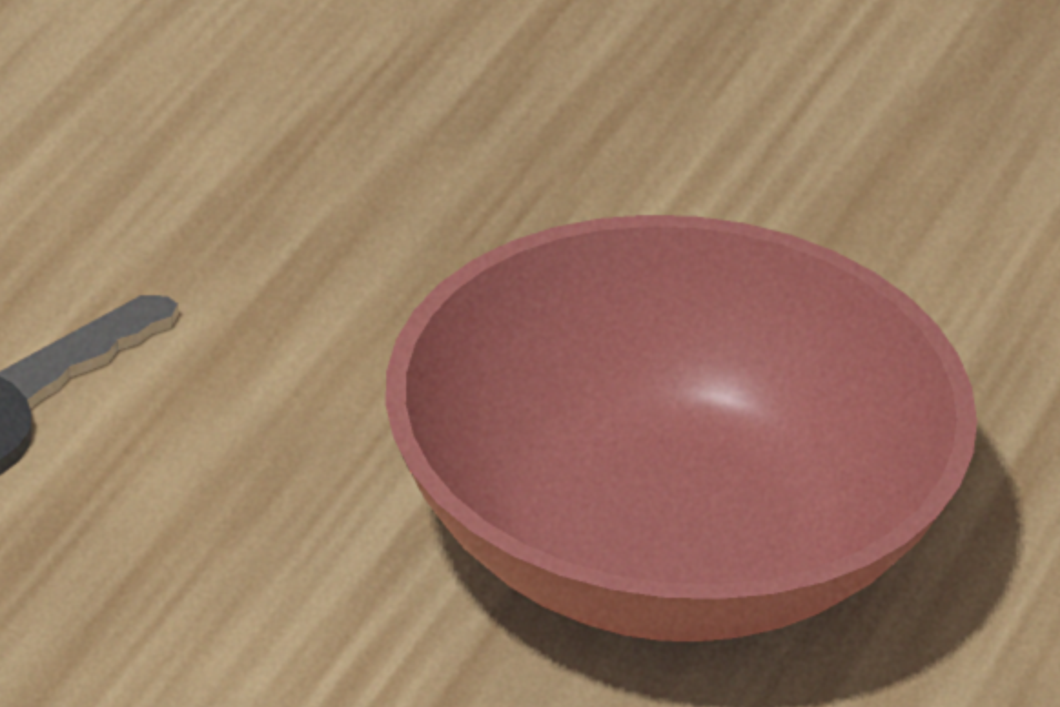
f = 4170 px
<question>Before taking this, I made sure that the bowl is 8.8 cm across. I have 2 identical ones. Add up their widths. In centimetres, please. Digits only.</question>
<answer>17.6</answer>
